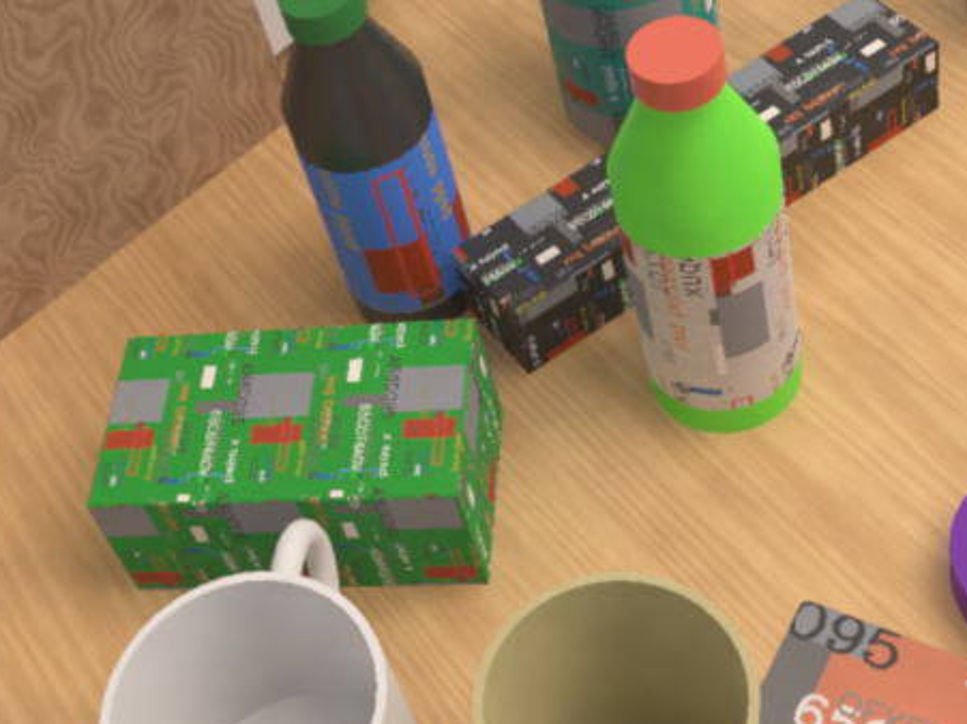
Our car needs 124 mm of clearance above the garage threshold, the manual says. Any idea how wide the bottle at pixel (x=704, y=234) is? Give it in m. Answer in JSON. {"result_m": 0.054}
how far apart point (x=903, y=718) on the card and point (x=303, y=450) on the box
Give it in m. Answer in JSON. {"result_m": 0.217}
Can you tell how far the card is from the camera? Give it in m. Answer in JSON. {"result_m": 0.605}
